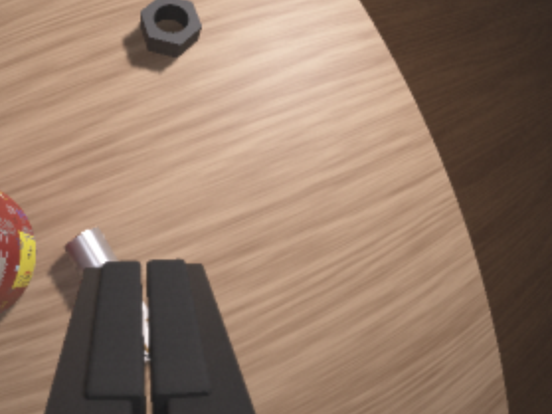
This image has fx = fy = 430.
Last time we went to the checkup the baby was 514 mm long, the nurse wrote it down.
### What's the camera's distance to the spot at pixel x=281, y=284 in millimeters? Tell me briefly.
Estimated at 238 mm.

